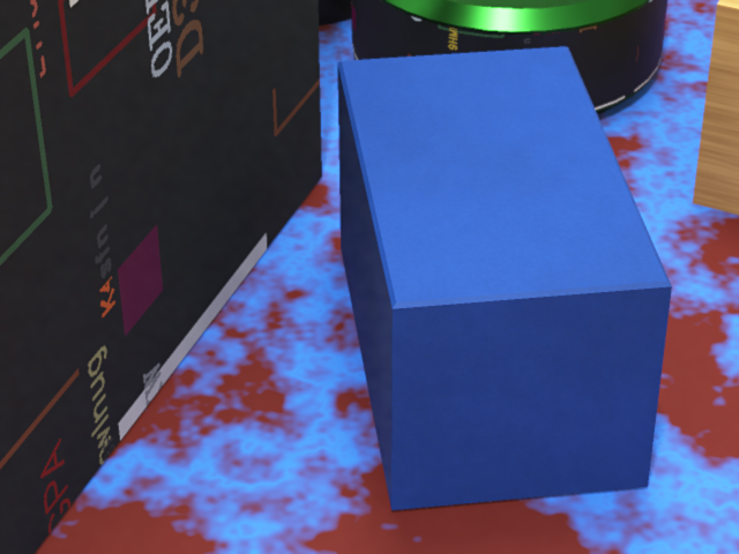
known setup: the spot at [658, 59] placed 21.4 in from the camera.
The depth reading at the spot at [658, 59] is 21.4 in.
